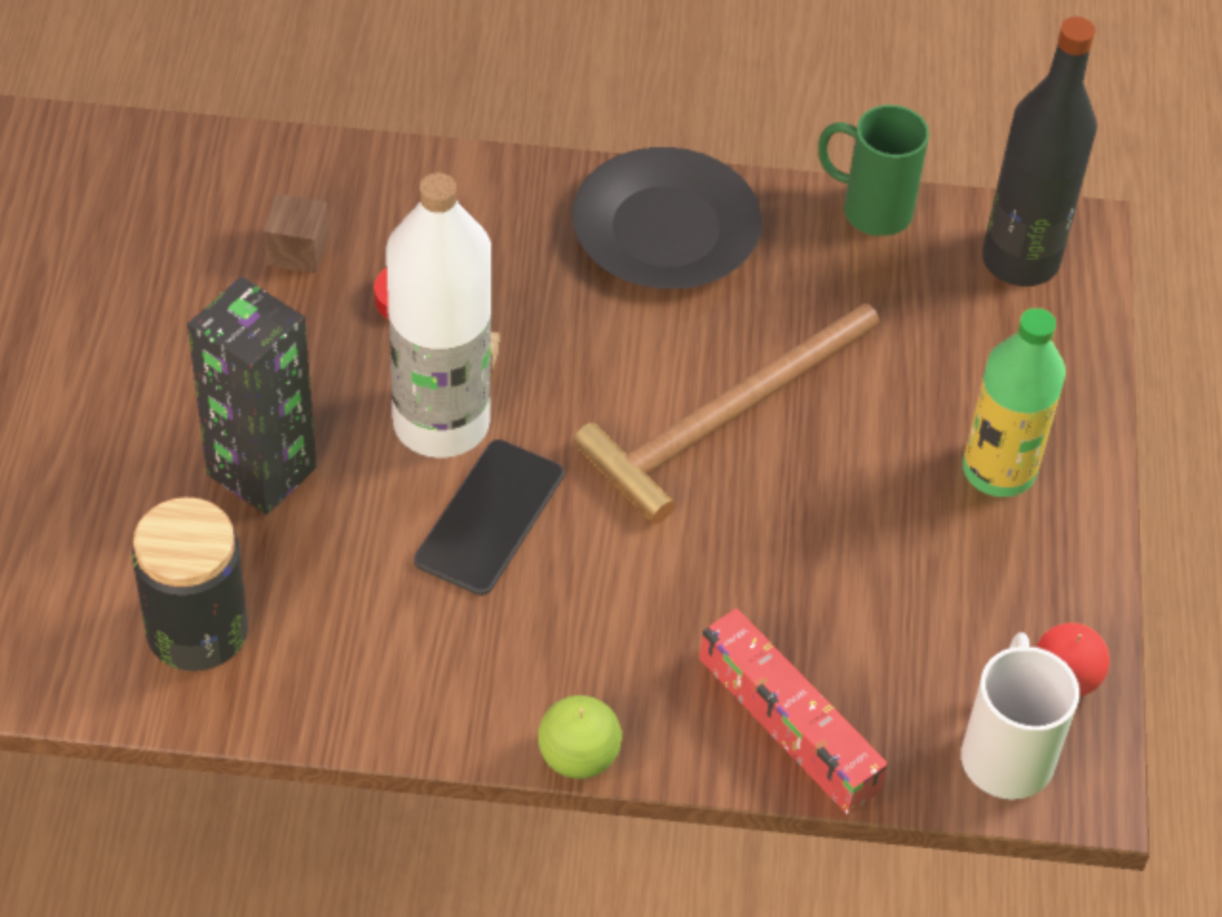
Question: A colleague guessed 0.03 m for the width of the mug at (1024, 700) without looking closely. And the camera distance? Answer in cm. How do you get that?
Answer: True size ≈ 7.5 cm
Edges: (975, 703), (1065, 733)
Size in pixels = √((1065 − 975)² + (733 − 703)²) = 95 px
Focal length ≈ 2700 px
Distance from the camera = focal length × true size / size in pixels = 2700 × 7.5 / 95 = 213.2 cm
